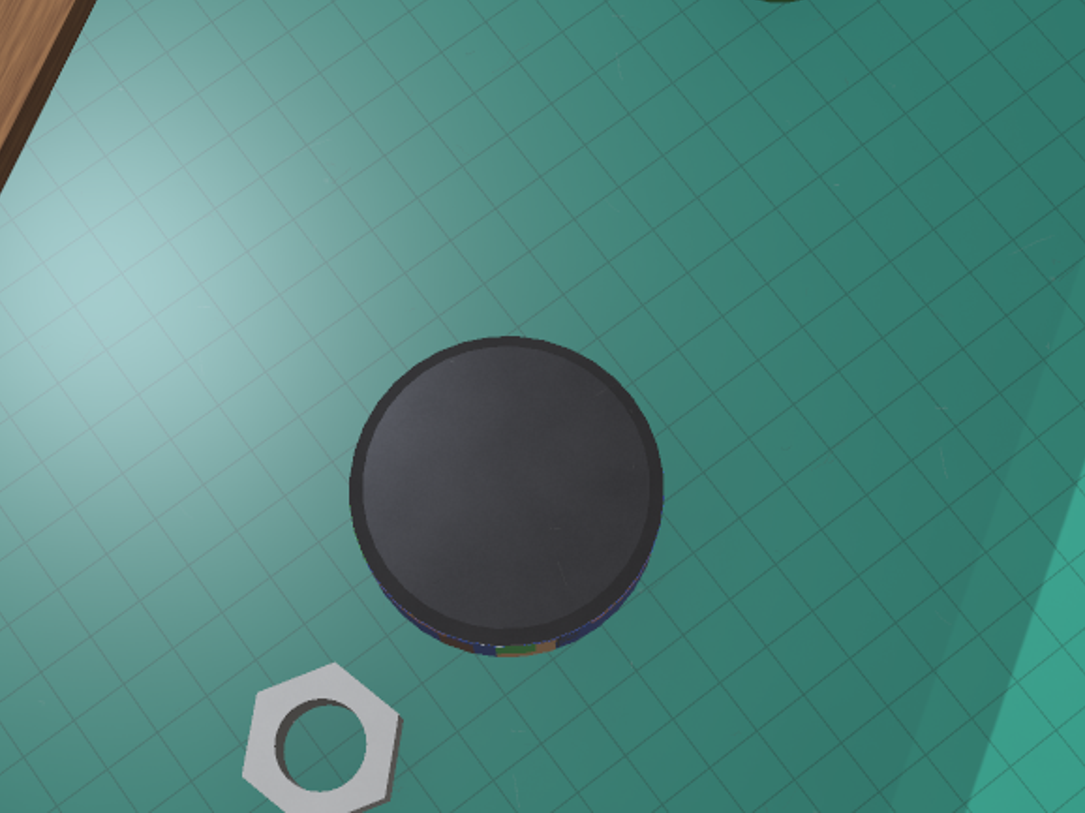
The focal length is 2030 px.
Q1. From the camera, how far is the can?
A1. 541 millimetres.

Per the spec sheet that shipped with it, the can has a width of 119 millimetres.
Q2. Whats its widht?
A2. 119 millimetres.

